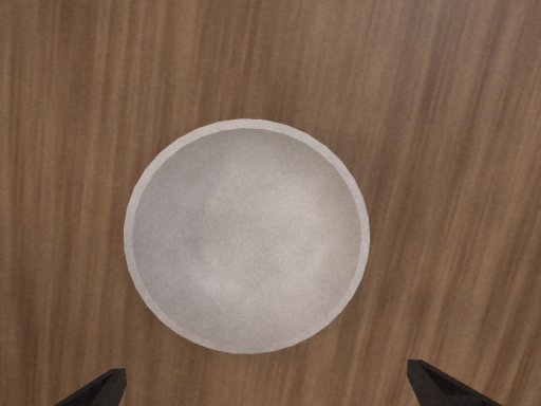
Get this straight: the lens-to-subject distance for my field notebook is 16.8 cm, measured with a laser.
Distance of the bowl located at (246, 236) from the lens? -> 16.9 cm
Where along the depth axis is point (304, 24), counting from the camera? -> 15.6 cm
